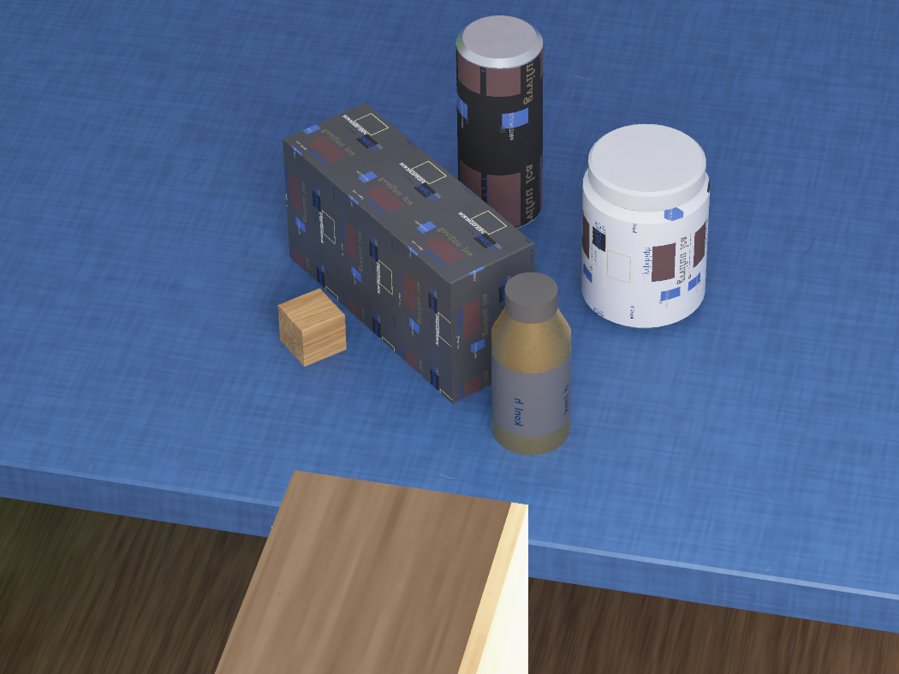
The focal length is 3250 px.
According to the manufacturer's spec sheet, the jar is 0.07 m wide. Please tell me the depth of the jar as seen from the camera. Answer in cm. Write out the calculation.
True size = 7.0 cm (given)
Edges: (582, 225), (707, 227)
Apparent size = sqrt((707 - 582)^2 + (227 - 225)^2) = 125 px
Distance = focal length * true size / apparent size = 3250 * 7.0 / 125 = 182.0 cm
